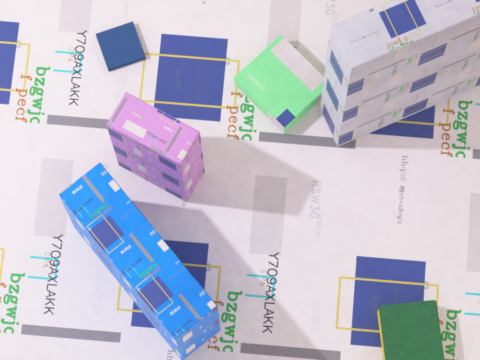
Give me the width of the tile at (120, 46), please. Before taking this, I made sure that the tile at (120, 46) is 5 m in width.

That 5 m doesn't fit this picture. I'd estimate 5cm.

